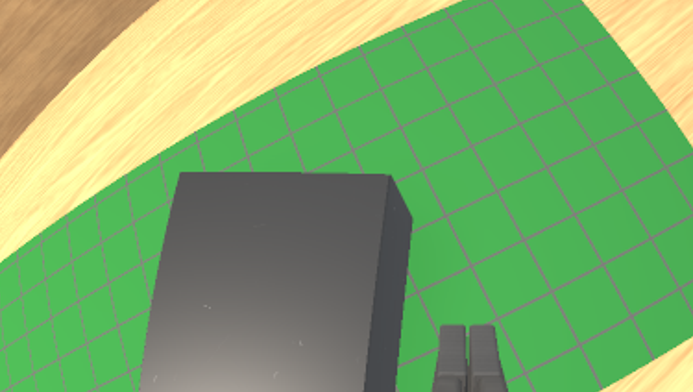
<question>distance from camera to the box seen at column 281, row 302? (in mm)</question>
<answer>211 mm</answer>
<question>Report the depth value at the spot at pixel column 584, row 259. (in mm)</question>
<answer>237 mm</answer>
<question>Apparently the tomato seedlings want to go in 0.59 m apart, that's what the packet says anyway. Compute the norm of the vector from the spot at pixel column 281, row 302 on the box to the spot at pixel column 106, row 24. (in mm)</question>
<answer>552 mm</answer>
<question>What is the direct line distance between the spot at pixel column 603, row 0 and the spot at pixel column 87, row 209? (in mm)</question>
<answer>378 mm</answer>
